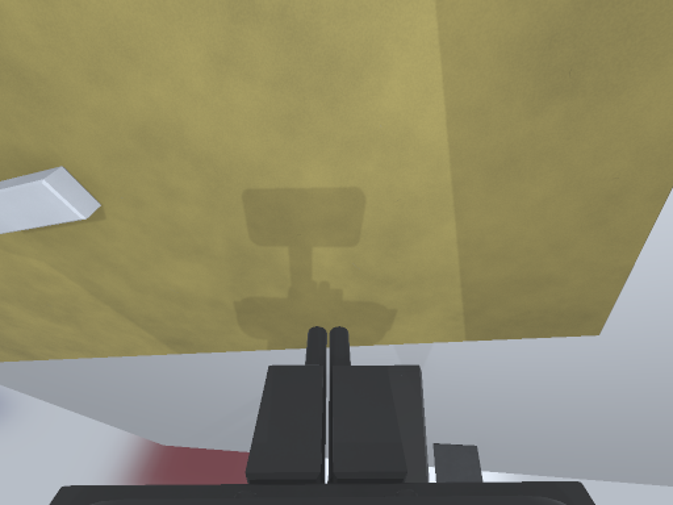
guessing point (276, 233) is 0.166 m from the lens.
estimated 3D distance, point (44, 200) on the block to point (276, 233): 0.132 m
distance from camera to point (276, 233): 0.192 m
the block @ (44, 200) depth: 0.173 m
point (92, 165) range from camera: 0.171 m
